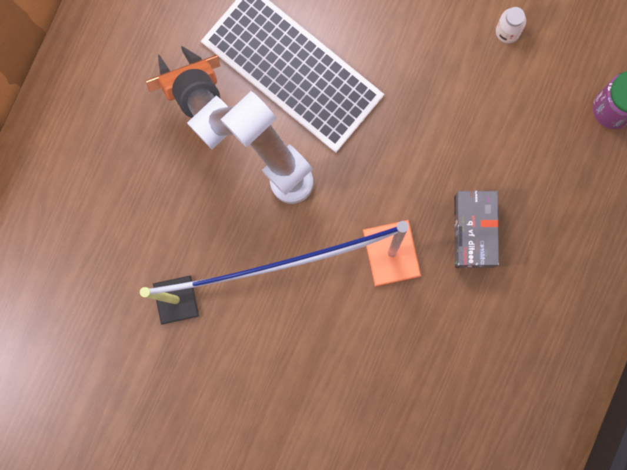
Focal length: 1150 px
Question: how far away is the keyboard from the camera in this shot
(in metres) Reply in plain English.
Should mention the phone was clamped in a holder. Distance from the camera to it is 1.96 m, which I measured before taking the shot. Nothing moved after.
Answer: The camera sees the keyboard at a depth of 1.96 m.

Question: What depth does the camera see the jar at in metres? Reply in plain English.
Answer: Seen from the camera, the jar lies at a depth of 1.84 m.

